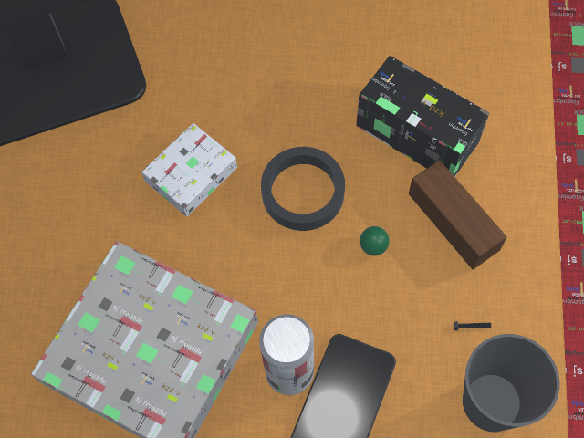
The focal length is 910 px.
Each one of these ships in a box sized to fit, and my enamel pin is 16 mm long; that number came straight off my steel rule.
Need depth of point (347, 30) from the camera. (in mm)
1174 mm
